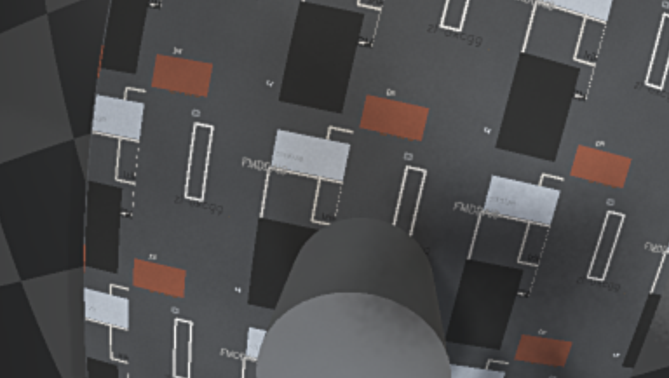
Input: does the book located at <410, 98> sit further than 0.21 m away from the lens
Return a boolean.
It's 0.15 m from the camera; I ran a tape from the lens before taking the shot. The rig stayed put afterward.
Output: False.
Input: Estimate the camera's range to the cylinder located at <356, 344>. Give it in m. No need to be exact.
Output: ~0.11 m.
